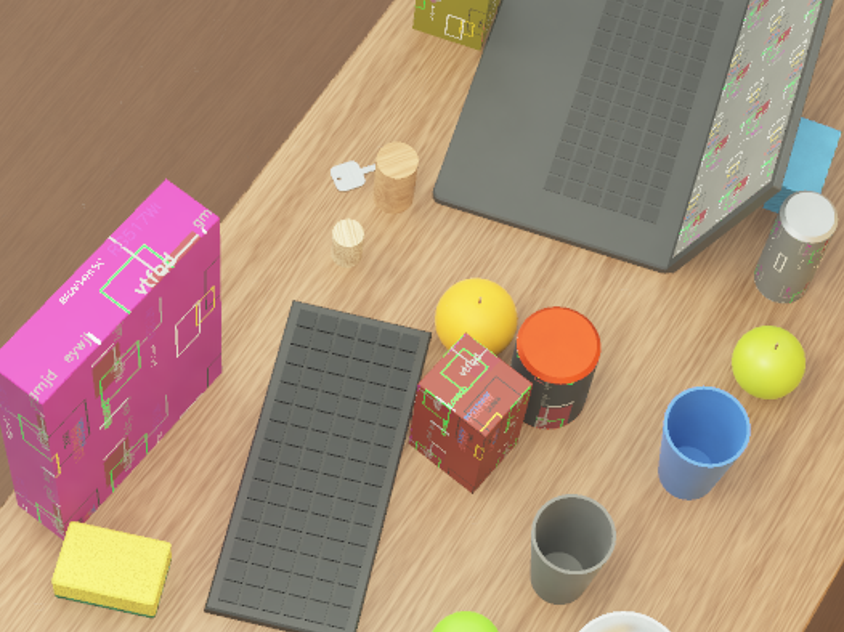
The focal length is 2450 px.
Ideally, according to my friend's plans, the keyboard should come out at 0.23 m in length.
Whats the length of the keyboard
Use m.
0.3
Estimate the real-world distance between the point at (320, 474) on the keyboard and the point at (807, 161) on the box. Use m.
0.55
